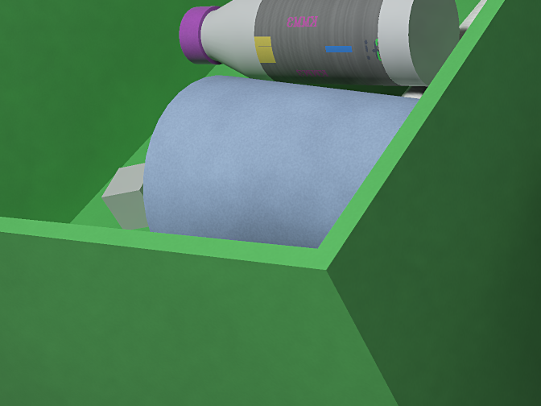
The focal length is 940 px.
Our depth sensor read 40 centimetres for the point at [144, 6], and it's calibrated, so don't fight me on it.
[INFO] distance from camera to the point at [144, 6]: 40 centimetres
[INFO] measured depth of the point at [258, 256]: 16 centimetres
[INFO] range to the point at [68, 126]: 37 centimetres
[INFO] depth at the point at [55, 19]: 37 centimetres
